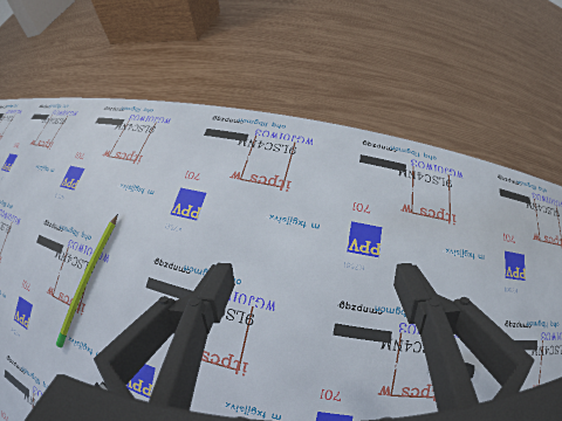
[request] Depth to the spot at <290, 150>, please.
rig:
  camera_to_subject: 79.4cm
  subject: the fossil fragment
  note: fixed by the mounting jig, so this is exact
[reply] It's about 28.6cm away.
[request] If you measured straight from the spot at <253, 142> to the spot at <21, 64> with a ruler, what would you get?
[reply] Approximately 270.5cm.
